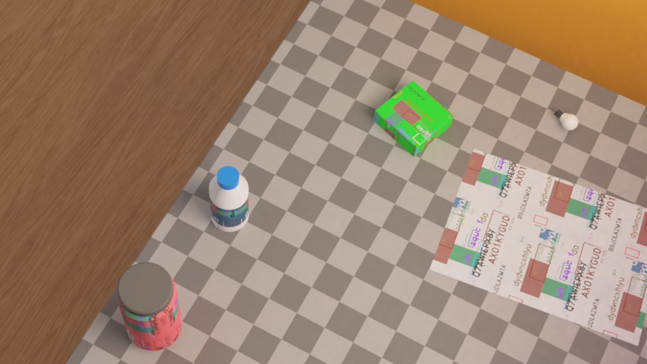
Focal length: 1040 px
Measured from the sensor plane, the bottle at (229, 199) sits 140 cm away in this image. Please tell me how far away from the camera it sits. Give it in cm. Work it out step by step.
Distance from the camera = 140.0 cm, as given
So the depth is 140.0 cm.
